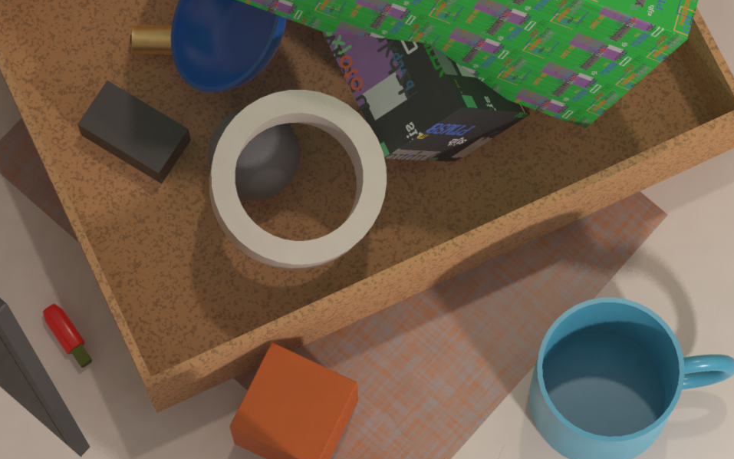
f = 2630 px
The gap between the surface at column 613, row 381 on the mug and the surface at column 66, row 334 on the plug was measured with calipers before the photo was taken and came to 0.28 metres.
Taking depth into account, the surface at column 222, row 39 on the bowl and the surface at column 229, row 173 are 0.11 metres apart.
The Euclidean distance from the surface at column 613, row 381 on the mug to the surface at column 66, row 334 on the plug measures 0.28 metres.
